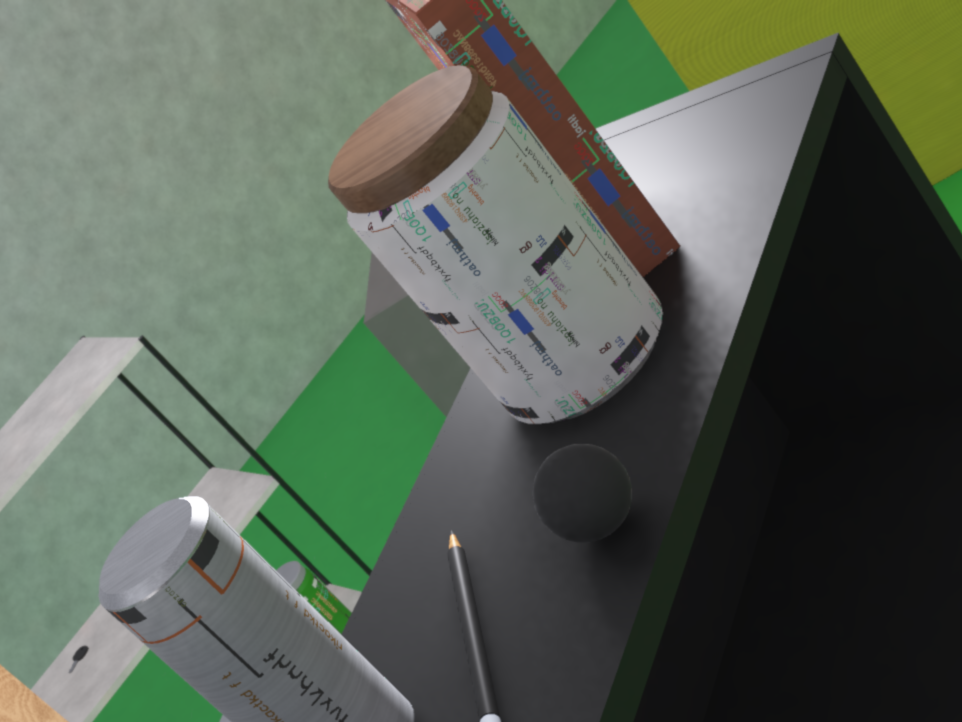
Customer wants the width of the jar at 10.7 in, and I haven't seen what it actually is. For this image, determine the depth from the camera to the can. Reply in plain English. Around 22.2 in.
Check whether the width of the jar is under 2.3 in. no
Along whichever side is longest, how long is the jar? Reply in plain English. I make the jar about 6.5 in.
